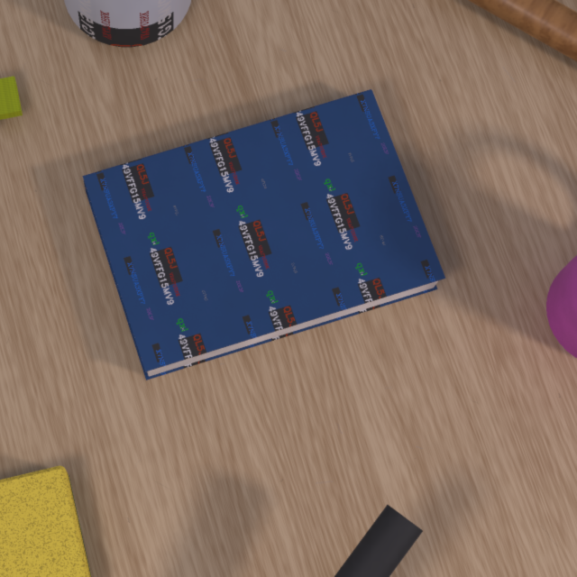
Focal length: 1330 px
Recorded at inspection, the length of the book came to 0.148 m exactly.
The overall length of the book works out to 0.148 m.
